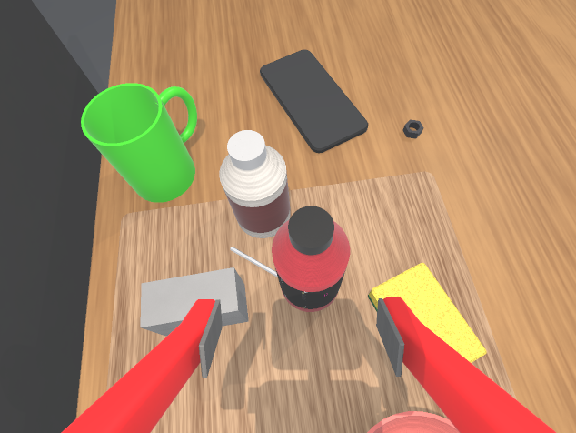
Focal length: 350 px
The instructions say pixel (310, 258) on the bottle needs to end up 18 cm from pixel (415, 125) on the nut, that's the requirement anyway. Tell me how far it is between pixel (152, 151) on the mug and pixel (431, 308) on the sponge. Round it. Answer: 29 cm
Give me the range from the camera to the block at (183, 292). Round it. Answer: 29 cm
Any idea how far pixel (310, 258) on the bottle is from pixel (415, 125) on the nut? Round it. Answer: 27 cm
